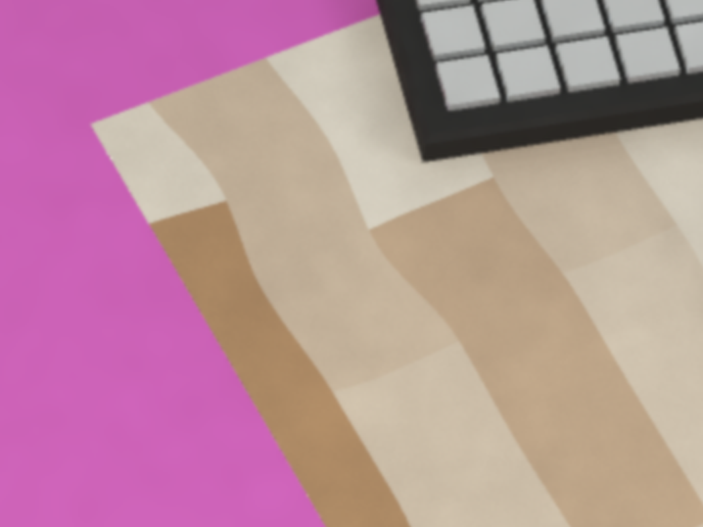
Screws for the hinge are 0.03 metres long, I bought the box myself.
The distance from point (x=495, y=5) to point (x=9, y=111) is 0.15 metres.
